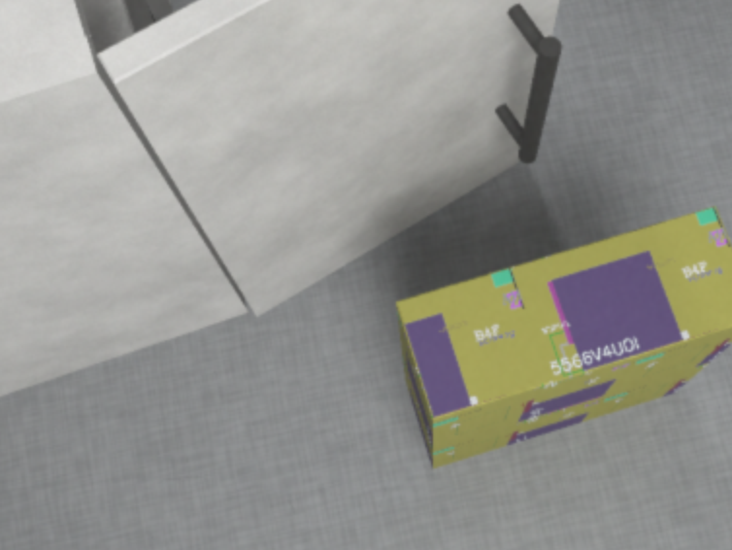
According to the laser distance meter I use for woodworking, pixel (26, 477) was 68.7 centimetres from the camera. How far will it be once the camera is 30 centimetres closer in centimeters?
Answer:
38.7 centimetres.
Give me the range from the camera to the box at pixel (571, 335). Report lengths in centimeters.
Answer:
Approximately 49.8 centimetres.
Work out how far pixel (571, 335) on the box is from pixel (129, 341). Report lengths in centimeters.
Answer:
Approximately 30 centimetres.
